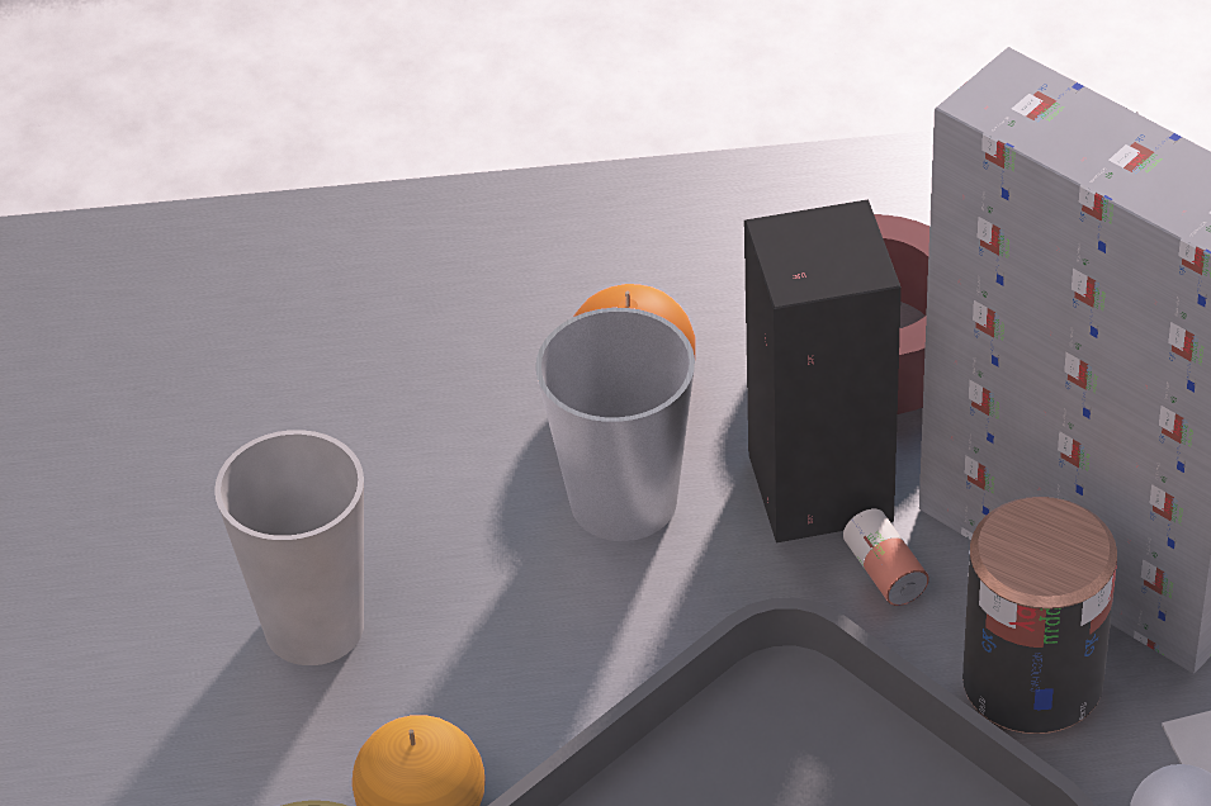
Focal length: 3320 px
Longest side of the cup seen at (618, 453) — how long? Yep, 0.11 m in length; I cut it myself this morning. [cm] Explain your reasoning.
Actual span = 11.0 cm (given)
Answer: 11.0 cm
